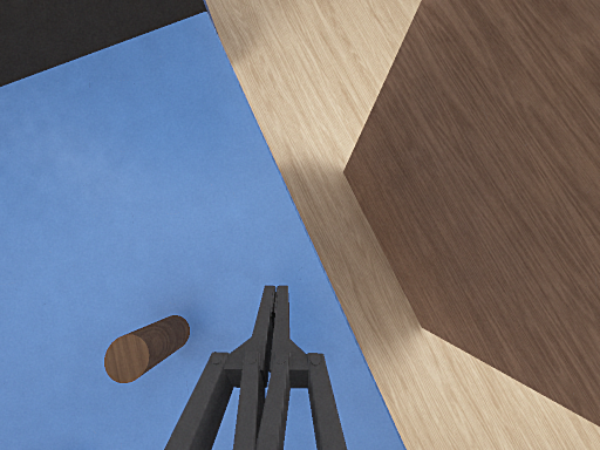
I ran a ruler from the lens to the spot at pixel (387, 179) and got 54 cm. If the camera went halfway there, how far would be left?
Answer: That would be 27 cm.
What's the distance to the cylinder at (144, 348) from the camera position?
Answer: 10.8 cm from the camera.
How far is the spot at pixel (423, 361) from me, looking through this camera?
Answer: 70.7 cm from the camera.
